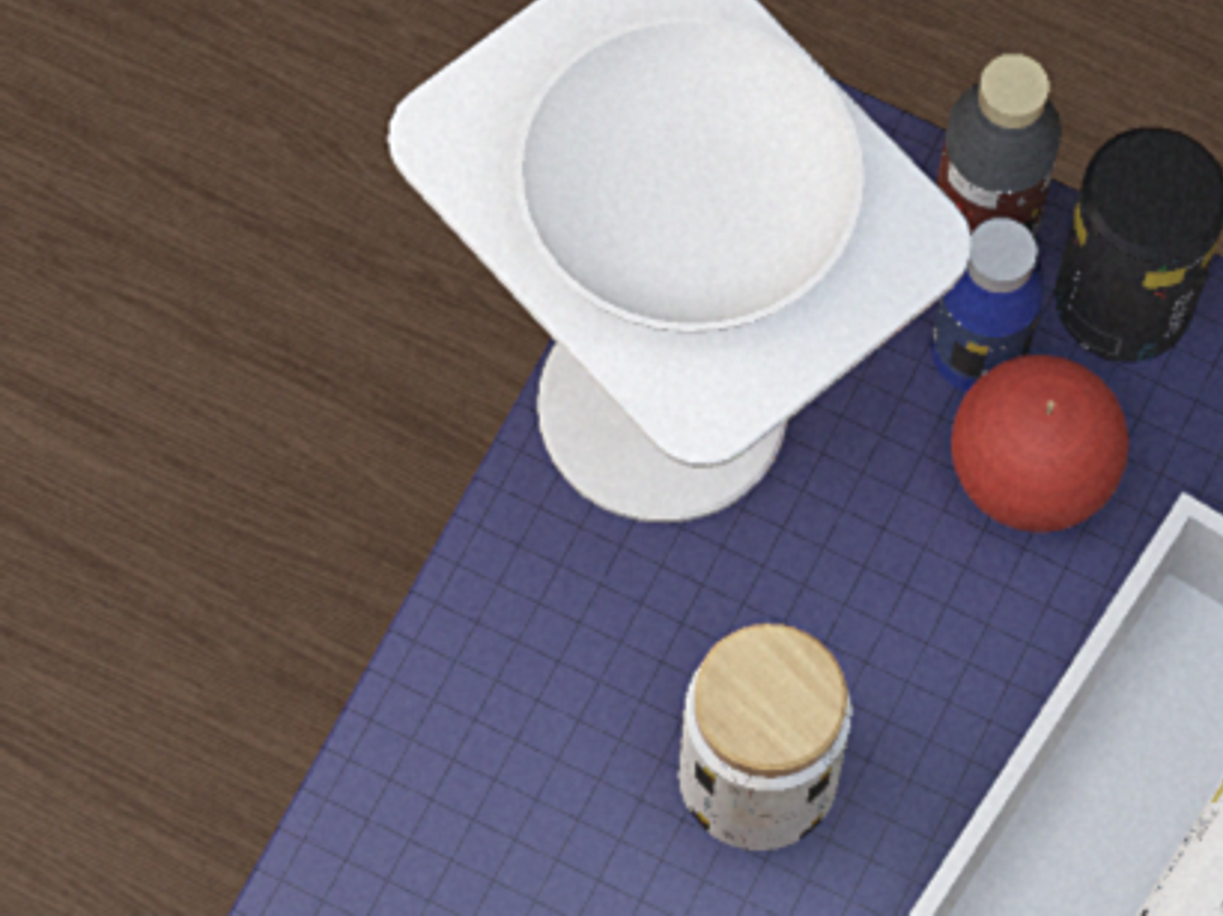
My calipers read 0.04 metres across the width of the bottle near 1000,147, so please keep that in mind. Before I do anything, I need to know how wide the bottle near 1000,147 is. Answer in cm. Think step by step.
Actual size = 4.0 cm (given)
Answer: 4.0 cm
